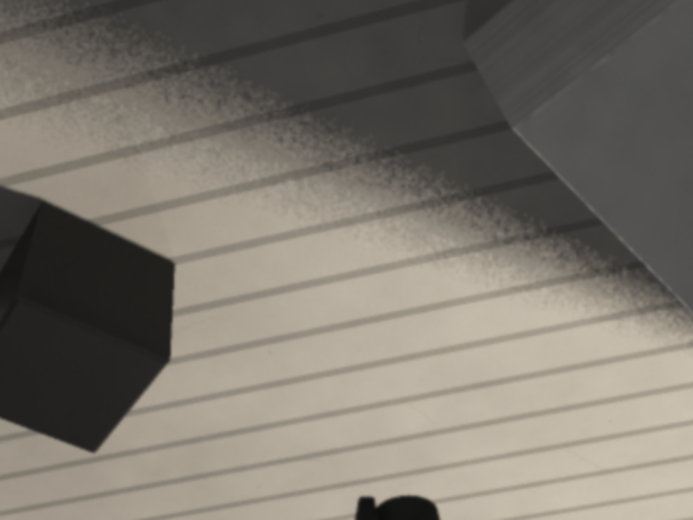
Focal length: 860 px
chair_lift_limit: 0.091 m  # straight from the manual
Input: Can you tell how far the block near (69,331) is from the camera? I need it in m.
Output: 0.244
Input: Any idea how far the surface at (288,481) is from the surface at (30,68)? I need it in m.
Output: 0.214
